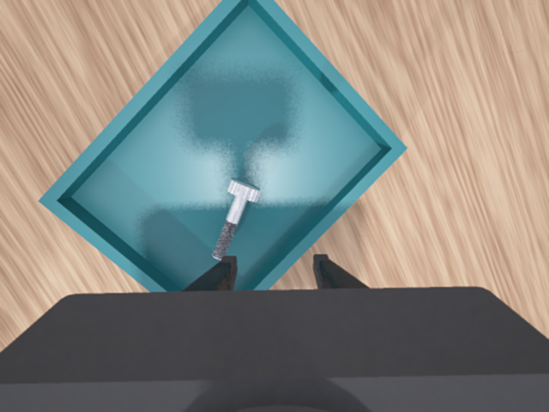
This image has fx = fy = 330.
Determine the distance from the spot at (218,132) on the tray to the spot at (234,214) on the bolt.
Roughly 50 millimeters in a straight line.
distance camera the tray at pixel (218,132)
About 196 millimeters.
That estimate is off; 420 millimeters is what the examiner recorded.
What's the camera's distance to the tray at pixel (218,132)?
The depth is 420 millimeters.
